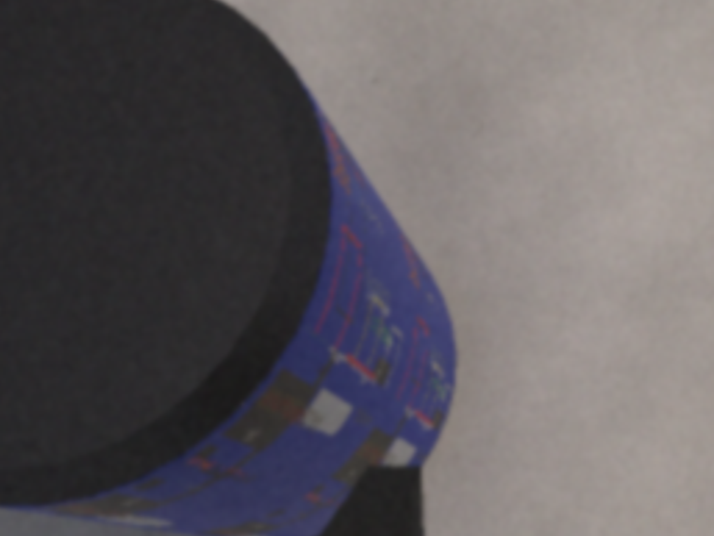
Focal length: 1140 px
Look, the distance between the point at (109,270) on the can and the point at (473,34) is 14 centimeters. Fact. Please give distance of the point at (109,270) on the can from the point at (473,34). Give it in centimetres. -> 14 centimeters
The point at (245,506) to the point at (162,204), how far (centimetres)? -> about 5.4 centimeters
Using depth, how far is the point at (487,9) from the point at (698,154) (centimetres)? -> about 6 centimeters
